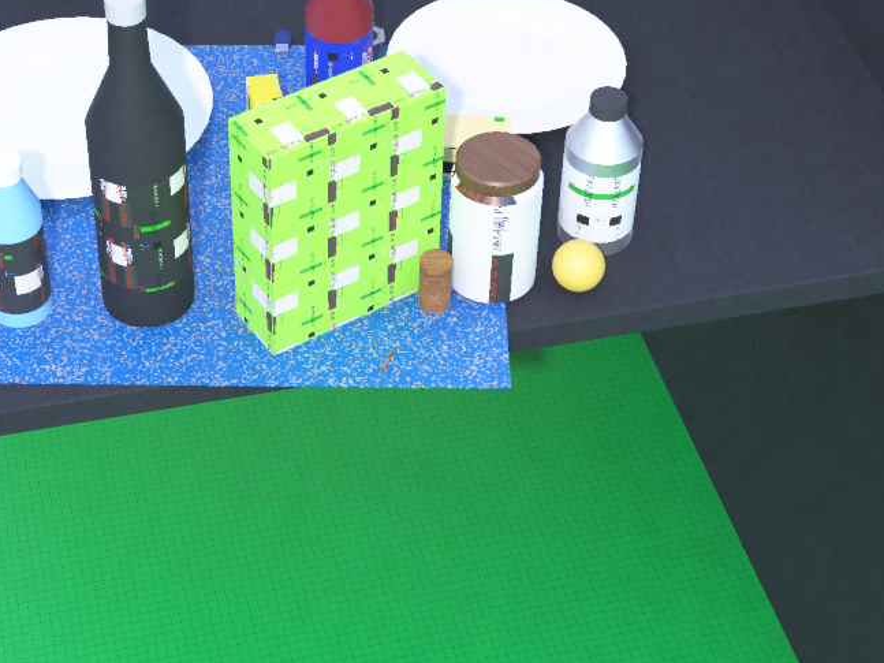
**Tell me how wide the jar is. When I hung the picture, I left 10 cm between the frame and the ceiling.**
About 7 cm

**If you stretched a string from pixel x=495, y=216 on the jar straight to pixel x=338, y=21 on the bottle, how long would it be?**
About 26 cm

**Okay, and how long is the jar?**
About 14 cm

